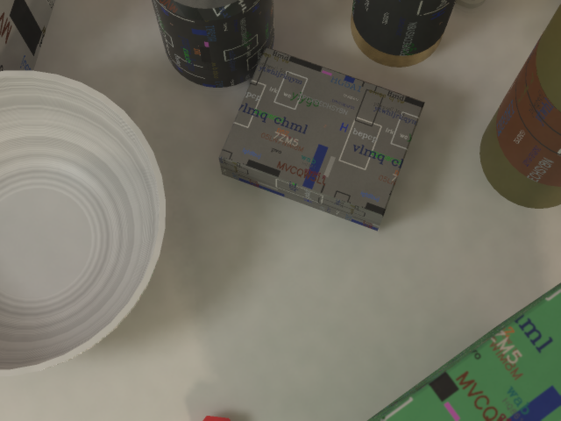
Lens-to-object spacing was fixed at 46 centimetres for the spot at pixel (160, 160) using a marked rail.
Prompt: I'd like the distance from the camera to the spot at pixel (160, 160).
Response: 46 centimetres, as you mentioned.

